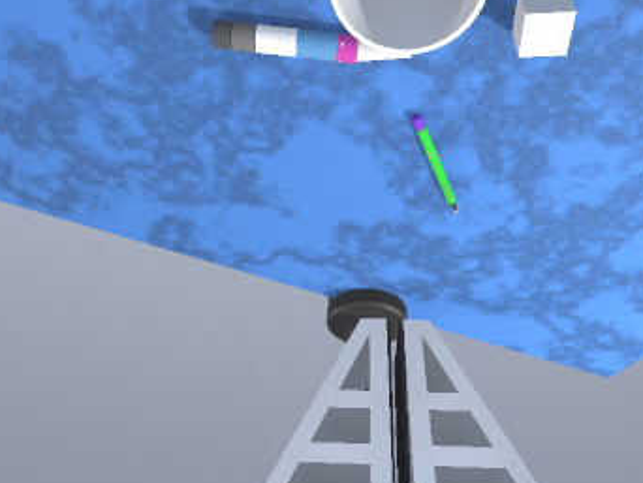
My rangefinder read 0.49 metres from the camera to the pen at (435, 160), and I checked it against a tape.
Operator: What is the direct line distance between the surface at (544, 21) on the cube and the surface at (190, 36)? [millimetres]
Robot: 239 mm
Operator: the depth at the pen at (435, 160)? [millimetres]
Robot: 490 mm
